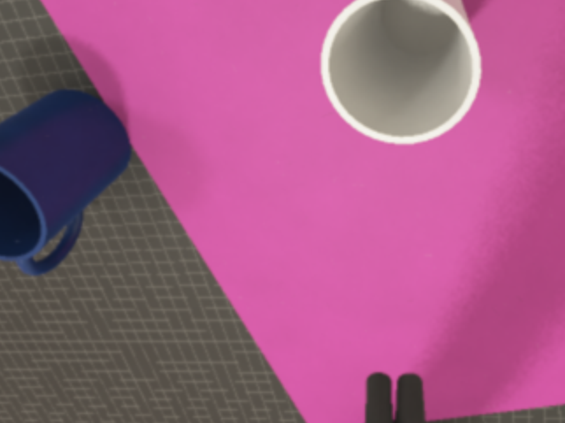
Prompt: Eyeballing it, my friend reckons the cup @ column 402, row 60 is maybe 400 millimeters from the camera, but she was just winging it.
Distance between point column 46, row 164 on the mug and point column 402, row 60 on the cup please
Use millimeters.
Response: About 216 millimeters

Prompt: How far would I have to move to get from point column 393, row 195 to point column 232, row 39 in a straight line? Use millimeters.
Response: About 146 millimeters

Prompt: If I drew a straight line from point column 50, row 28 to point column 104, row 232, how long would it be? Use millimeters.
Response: About 161 millimeters

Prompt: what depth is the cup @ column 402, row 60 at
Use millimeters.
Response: About 334 millimeters

